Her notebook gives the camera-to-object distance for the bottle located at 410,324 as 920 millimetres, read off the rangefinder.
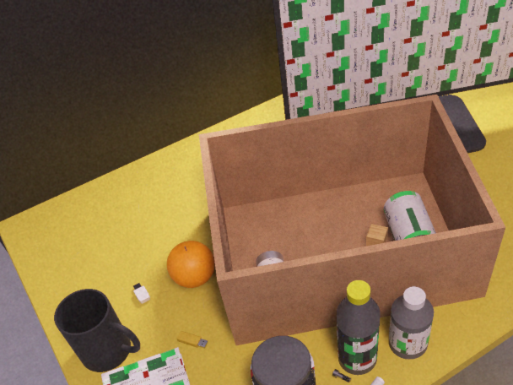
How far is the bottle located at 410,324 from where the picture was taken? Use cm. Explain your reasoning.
Distance from the camera = 92.0 cm (as stated)
There's nothing to calculate: the depth is 92.0 cm.
